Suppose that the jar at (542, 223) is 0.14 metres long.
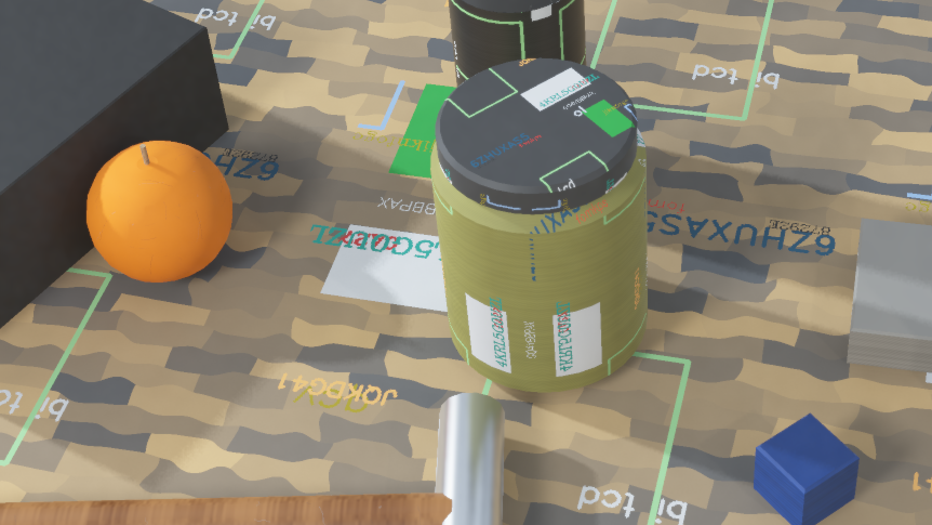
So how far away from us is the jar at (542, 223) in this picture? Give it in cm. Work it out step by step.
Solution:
Physical size = 14.0 cm (your figure)
Edges: (537, 58), (541, 392)
Apparent size = √((541 − 537)² + (392 − 58)²) = 334 px
Focal length ≈ 1810 px
Depth = focal length × physical size / apparent size = 1810 × 14.0 / 334 = 75.9 cm
